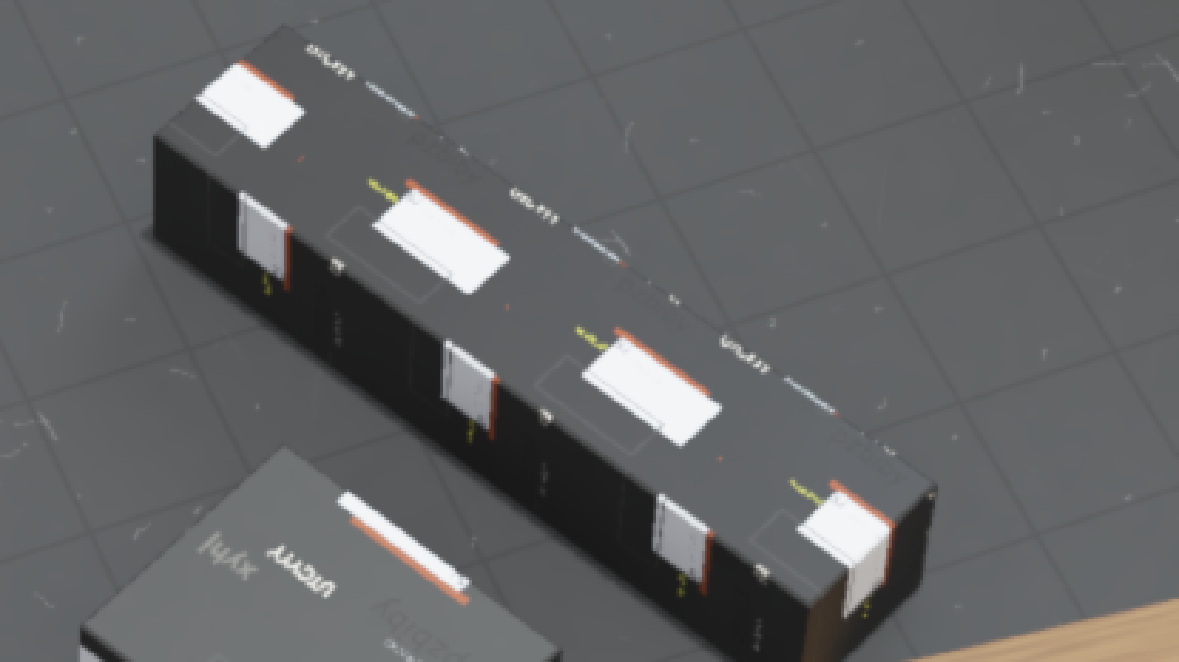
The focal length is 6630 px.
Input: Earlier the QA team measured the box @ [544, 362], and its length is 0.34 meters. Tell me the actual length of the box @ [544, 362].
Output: 0.34 meters.
